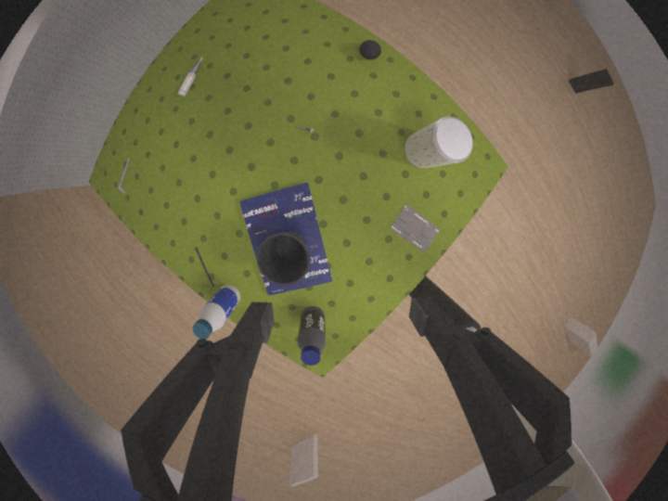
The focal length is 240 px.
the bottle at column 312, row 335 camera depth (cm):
35.8
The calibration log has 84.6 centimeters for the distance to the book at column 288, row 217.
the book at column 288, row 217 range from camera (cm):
84.6
